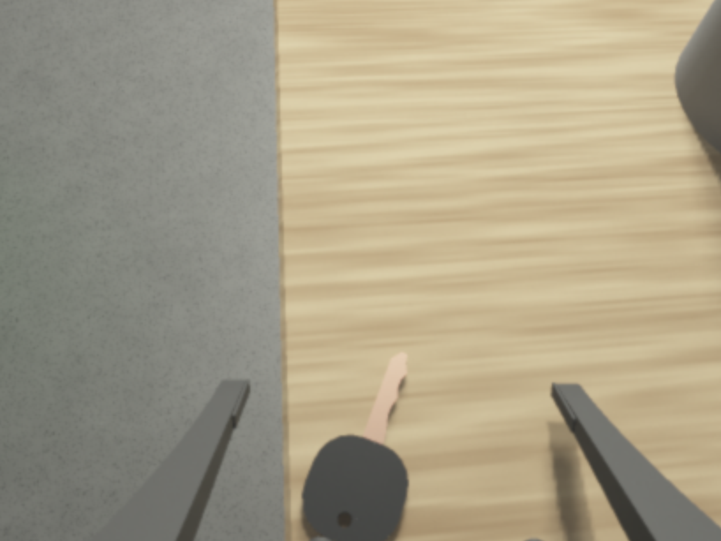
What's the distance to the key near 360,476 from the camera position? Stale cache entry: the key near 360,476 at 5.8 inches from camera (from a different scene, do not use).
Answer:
~6.4 inches
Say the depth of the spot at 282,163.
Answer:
~8.6 inches
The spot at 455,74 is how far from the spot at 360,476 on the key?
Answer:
~6.5 inches
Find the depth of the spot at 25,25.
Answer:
~47.9 inches
